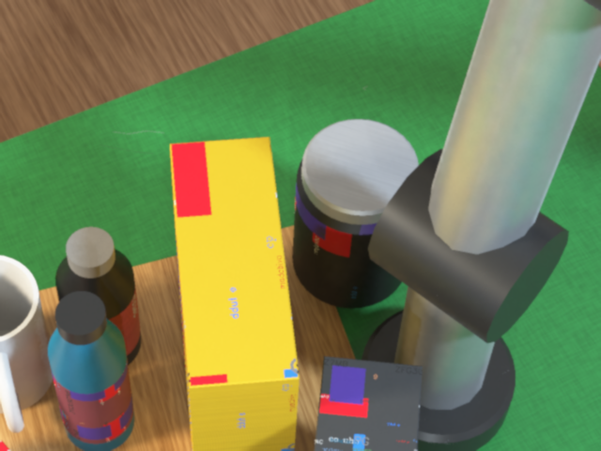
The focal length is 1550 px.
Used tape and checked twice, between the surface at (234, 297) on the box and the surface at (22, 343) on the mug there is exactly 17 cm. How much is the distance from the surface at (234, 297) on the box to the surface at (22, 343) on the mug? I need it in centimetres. 17 cm
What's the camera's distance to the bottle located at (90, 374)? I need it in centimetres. That's 89.6 cm.
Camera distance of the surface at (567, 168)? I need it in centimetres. The camera is 111.3 cm from the surface at (567, 168).
